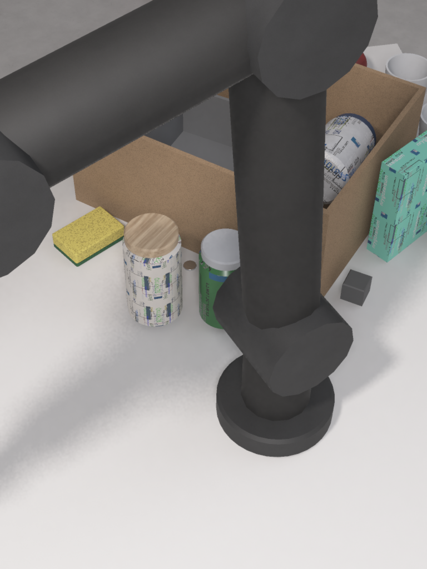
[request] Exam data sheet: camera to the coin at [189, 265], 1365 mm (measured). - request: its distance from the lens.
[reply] 1365 mm
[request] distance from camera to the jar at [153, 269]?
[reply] 1205 mm
